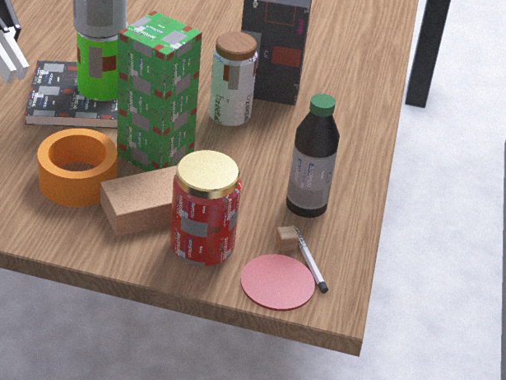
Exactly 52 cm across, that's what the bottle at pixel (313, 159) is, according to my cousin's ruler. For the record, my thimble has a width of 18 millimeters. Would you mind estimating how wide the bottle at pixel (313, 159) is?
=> Roughly 52 millimeters. The 52 cm figure must have the wrong number or unit.
